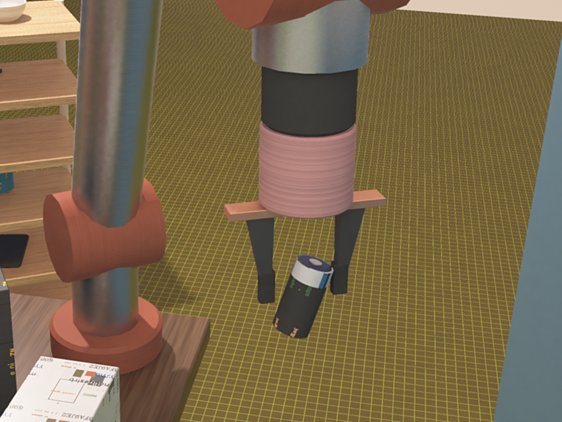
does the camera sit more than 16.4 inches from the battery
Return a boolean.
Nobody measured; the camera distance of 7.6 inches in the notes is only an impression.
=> True
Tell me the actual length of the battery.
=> 2.2 inches
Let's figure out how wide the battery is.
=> 1 inch
